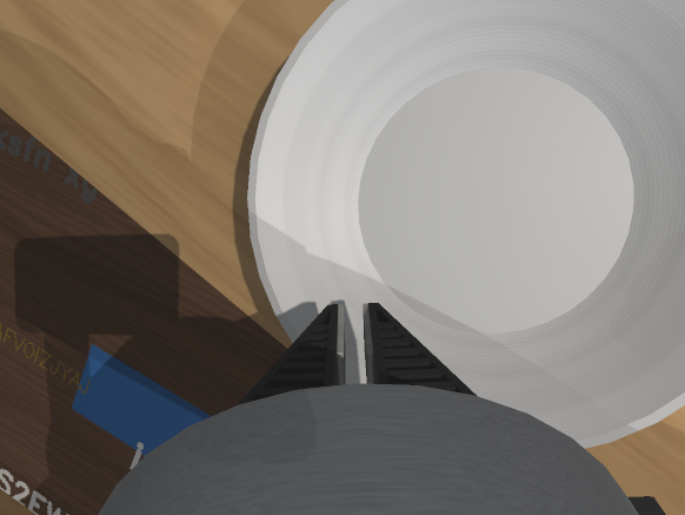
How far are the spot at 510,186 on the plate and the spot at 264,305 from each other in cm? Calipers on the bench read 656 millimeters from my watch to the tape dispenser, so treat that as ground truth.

10.6

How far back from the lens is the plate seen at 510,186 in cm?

15.7

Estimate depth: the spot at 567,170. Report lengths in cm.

15.2

